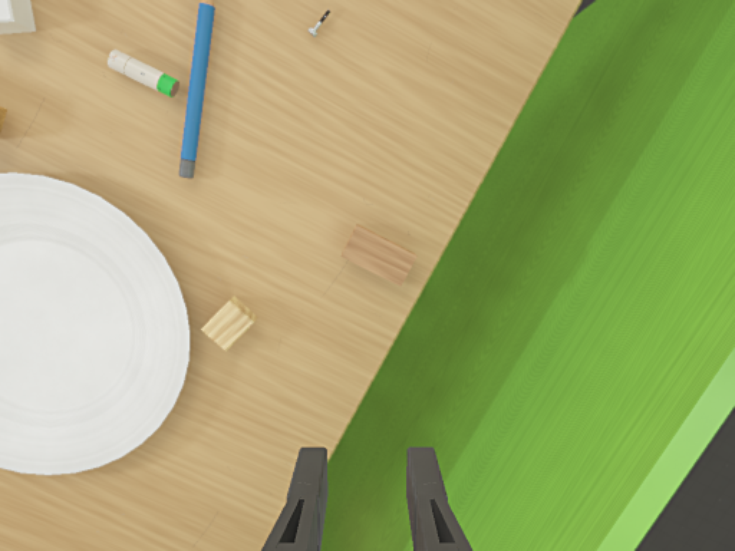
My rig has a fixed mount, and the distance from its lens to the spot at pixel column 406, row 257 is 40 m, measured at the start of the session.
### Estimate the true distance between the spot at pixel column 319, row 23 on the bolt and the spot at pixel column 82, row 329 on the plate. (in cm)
about 31.5 cm

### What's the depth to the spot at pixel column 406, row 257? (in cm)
I think there's been a mix-up: it looks like 40.1 cm, not 40 m.

